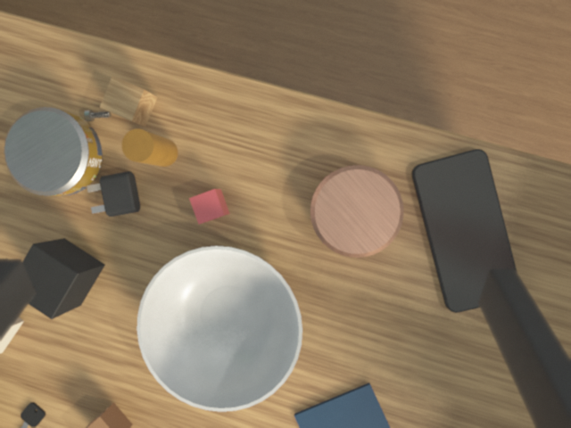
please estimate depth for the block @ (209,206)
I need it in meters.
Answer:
The camera is 0.406 metres from the block @ (209,206).
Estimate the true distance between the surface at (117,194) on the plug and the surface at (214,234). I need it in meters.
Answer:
It's about 0.103 metres.
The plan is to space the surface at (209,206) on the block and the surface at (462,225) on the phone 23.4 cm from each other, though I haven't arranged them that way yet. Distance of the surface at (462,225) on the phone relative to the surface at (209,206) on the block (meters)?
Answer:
Roughly 0.242 metres in a straight line.
